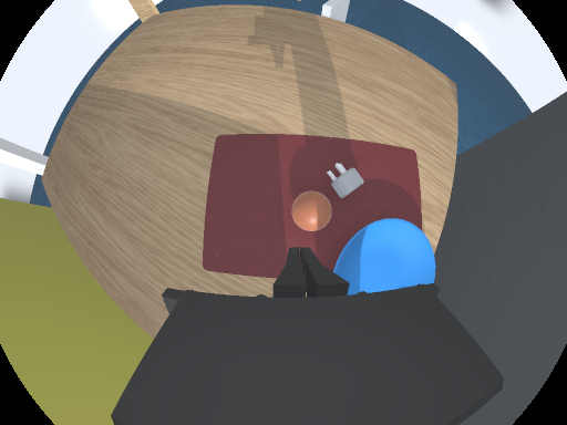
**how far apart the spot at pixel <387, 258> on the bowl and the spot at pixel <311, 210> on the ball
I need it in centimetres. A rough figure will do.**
16 centimeters

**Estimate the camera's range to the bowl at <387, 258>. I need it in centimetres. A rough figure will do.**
28 centimeters

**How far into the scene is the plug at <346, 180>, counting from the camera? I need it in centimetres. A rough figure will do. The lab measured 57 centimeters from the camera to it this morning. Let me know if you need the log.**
57 centimeters

